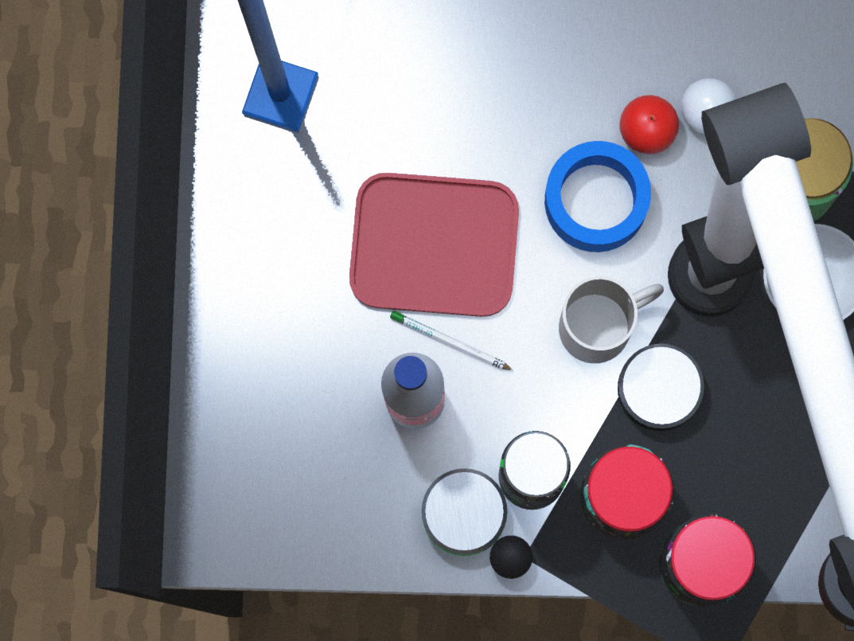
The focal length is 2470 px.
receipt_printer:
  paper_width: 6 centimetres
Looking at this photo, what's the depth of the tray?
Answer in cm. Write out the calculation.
Real size: about 16.6 cm
Edges: (352, 237), (515, 251)
Size in the image = sqrt((515 - 352)^2 + (251 - 237)^2) = 164 px
Depth = focal length * real size / size in the image = 2470 * 16.6 / 164 = 250.0 cm
